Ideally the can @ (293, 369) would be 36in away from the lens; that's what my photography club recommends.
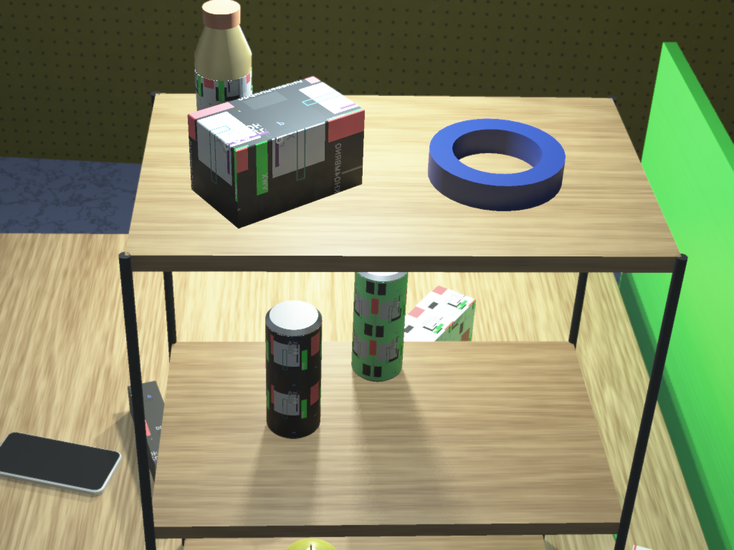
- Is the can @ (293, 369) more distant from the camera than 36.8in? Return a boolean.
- True
